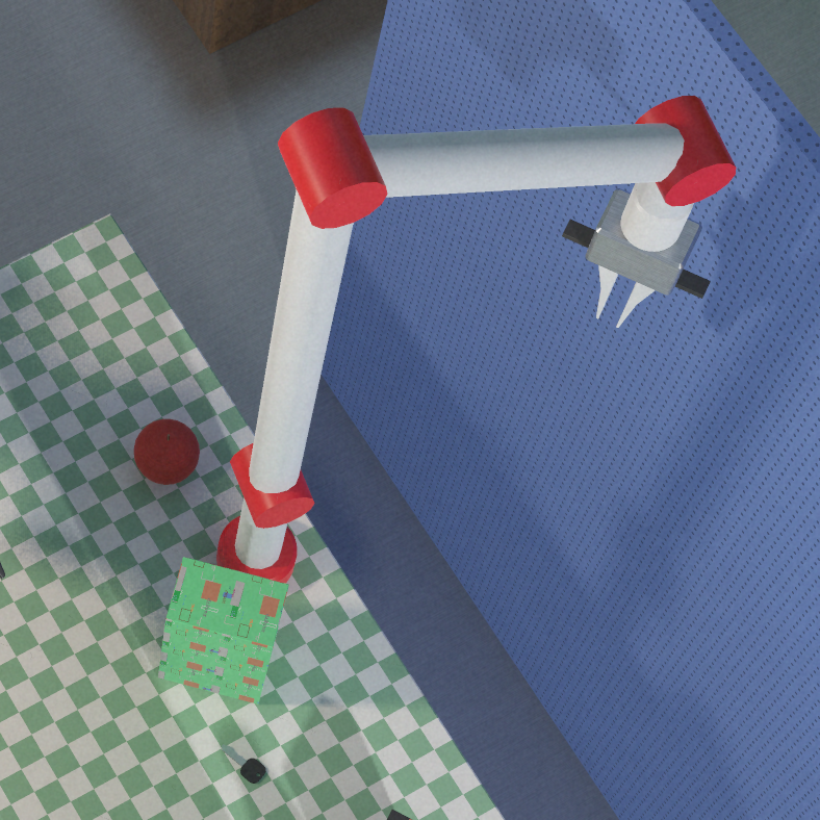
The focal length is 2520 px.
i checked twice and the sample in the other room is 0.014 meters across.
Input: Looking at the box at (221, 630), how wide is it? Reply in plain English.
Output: Somewhere near 0.1 meters.
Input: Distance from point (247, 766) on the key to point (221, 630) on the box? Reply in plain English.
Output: roughly 0.18 meters
